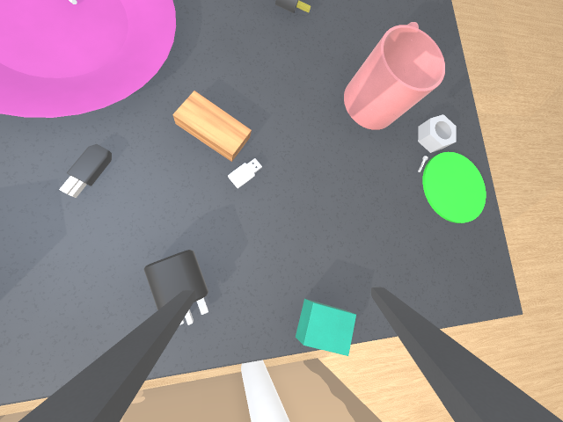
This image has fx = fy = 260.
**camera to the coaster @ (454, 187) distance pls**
About 13 in.

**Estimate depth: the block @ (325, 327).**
9 in or so.

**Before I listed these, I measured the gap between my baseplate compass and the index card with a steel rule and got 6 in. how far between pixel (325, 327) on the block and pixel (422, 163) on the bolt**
They're about 9 in apart.

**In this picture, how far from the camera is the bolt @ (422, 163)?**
The depth is 13 in.

